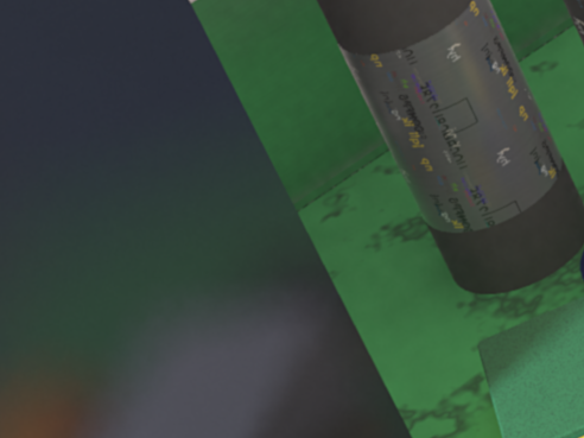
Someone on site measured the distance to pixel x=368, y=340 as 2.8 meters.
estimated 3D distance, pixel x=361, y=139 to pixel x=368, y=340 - 0.2 meters
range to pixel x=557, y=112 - 2.9 meters
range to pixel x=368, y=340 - 2.8 meters
